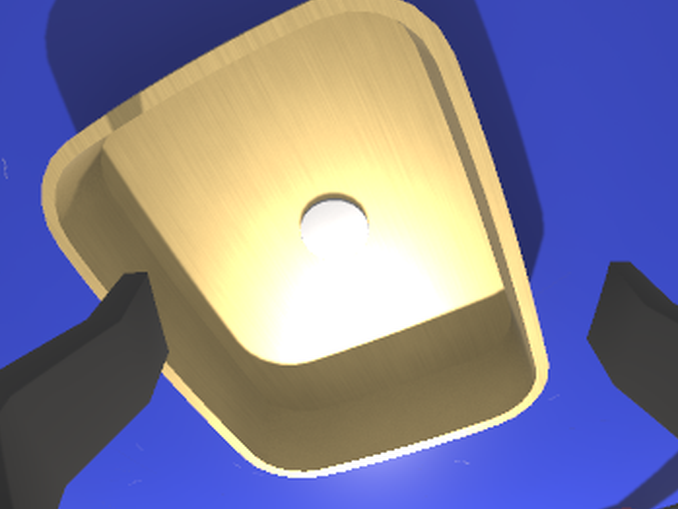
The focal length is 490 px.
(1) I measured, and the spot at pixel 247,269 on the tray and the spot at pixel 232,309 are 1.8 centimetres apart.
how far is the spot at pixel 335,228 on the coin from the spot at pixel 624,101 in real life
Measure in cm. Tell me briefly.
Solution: I get 9.7 centimetres.
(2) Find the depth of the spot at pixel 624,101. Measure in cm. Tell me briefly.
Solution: The camera is 12.5 centimetres from the spot at pixel 624,101.
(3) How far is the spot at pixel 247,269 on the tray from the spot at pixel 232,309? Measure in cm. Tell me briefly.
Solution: The answer is 1.8 centimetres.
